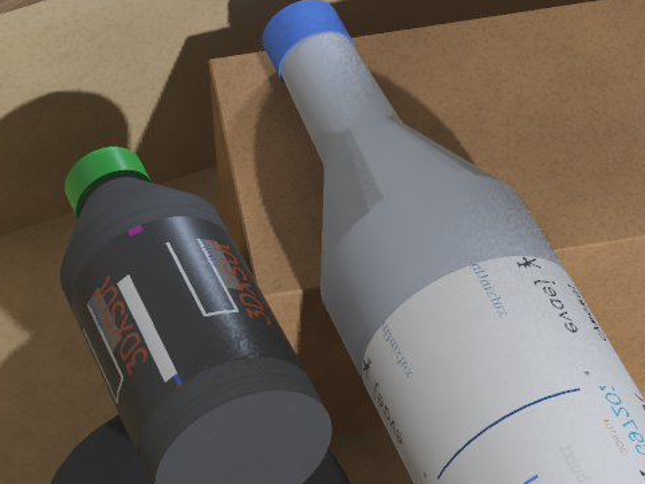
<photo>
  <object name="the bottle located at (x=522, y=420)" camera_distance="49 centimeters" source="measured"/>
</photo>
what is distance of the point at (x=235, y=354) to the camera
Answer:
51.9 centimeters
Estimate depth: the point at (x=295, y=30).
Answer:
58.9 centimeters
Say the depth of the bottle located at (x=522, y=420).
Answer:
49 centimeters
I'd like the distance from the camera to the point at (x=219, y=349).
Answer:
51.9 centimeters
